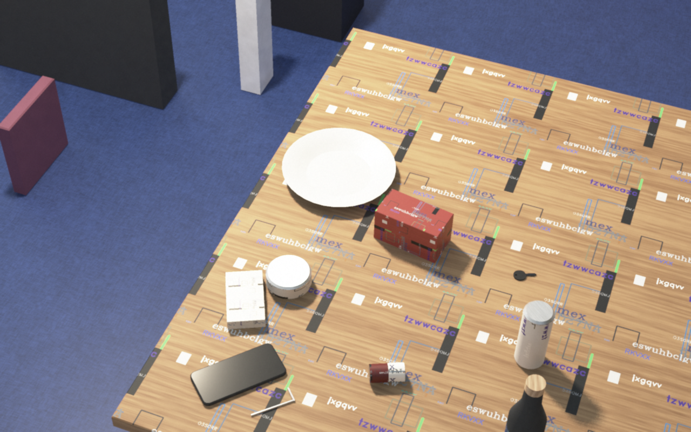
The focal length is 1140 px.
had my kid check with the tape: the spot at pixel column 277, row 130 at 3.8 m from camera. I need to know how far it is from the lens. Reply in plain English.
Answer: The spot at pixel column 277, row 130 sits 3.8 m from the camera.
